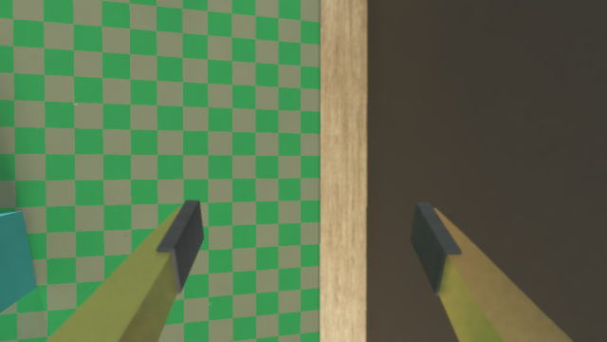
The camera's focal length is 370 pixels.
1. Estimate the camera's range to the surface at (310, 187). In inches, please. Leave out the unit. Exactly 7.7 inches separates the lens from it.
7.7
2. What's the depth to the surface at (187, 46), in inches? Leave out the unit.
7.1
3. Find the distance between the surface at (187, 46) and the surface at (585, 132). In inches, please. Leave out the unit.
17.6
